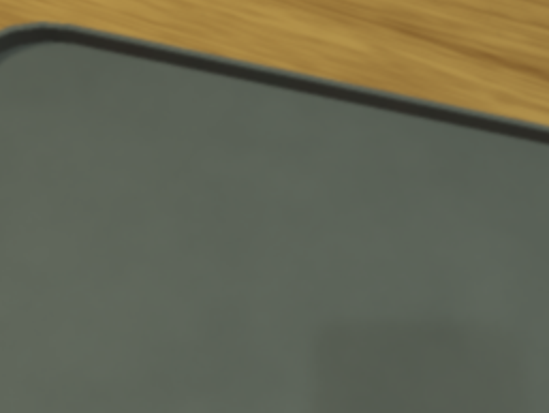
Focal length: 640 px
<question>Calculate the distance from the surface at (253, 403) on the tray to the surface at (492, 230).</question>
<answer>I'd say 110 millimetres.</answer>
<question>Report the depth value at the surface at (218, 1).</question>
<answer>It's roughly 289 millimetres from the lens.</answer>
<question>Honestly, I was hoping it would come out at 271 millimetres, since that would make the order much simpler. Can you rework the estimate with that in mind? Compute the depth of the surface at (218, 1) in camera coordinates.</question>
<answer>Approximately 289 millimetres.</answer>
